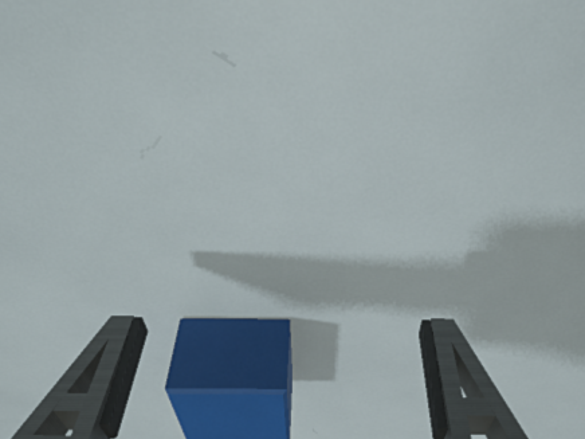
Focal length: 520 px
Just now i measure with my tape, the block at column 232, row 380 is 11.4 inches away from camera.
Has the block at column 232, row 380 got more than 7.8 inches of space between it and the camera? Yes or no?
yes
